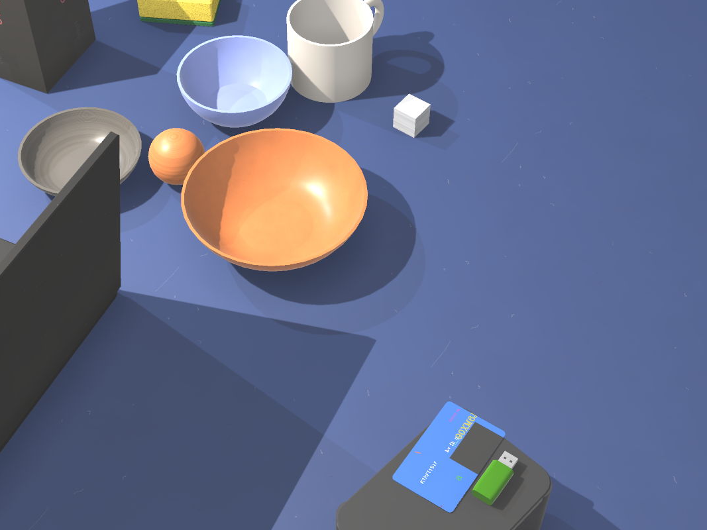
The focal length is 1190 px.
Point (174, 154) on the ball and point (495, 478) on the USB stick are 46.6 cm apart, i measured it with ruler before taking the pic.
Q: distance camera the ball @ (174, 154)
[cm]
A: 116.1 cm.
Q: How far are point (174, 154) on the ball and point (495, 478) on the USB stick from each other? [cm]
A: 46.6 cm.
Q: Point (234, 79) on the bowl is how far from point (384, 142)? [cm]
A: 18.4 cm.
